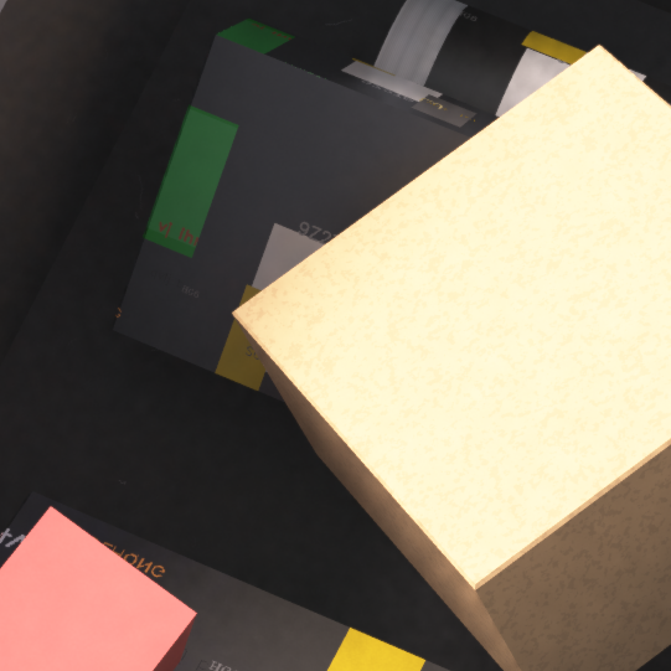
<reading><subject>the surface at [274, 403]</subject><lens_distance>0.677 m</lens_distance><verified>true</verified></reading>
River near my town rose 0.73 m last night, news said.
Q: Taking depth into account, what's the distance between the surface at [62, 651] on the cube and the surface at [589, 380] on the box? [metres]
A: Straight line: 0.101 m.
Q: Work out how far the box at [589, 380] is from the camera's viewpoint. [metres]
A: The depth is 0.556 m.
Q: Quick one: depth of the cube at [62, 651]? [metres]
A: 0.549 m.
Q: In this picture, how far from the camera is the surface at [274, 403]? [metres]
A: Depth: 0.677 m.
